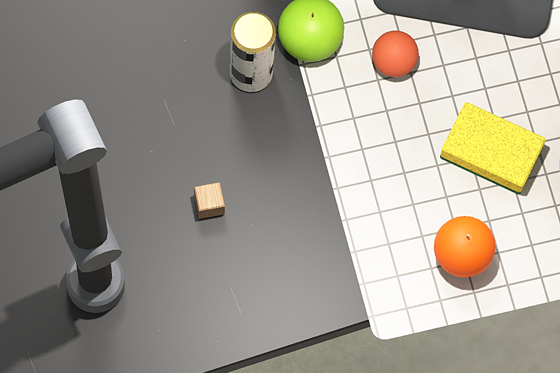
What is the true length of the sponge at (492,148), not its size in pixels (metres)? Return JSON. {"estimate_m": 0.11}
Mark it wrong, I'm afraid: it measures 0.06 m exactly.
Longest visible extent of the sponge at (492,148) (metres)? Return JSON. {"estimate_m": 0.06}
